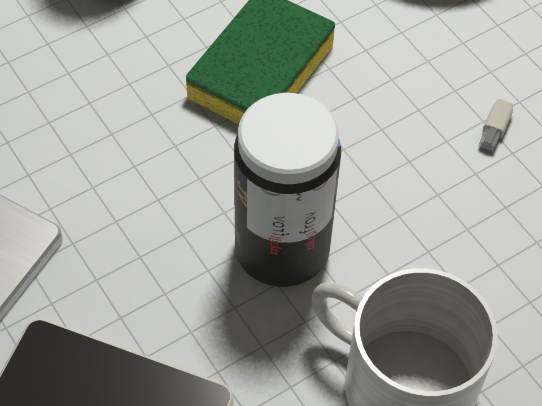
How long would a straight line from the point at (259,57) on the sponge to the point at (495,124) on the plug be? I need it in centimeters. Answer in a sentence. I get 18.7 centimetres.
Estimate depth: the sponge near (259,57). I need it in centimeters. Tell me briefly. 93.6 centimetres from the camera.
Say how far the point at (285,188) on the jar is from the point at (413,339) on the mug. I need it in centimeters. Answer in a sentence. My estimate is 15.8 centimetres.
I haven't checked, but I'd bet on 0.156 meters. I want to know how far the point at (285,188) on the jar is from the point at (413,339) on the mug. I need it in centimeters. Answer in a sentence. My estimate is 15.8 centimetres.
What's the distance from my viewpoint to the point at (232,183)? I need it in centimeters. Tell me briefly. About 90.5 centimetres from the camera.
